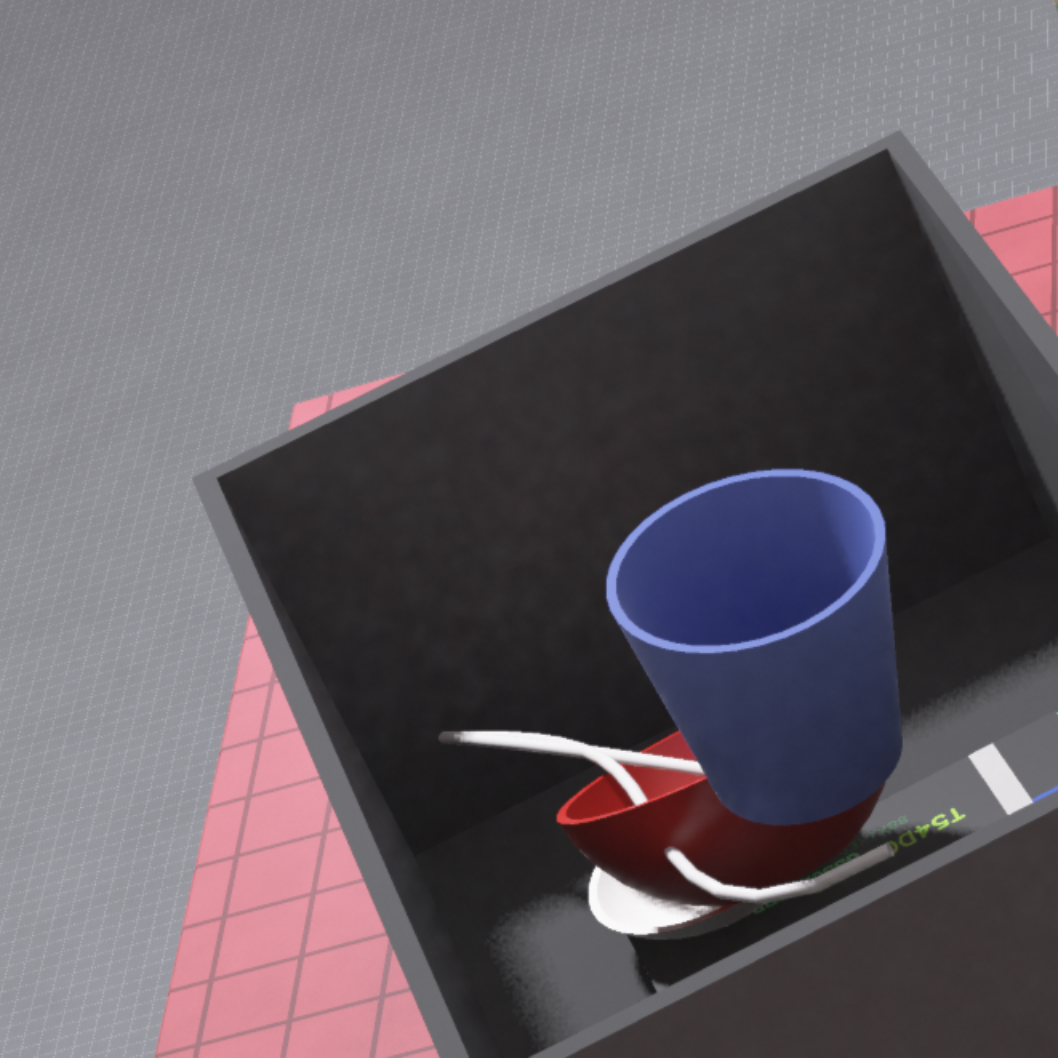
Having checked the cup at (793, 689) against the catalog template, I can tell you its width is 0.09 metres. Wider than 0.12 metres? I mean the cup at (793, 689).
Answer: No.
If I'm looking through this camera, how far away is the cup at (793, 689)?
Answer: 1.89 metres.
